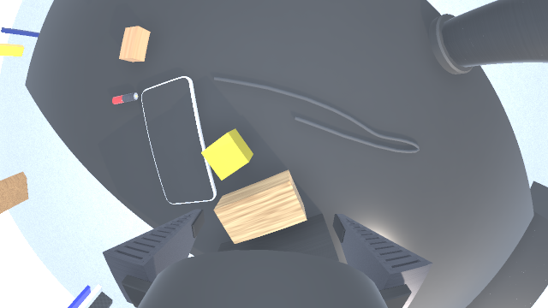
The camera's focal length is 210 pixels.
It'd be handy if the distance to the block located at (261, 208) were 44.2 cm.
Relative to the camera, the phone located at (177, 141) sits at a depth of 23.3 cm.
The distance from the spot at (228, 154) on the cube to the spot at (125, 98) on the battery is 17 cm.
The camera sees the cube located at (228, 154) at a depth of 20.5 cm.
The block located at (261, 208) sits 21.5 cm from the camera.
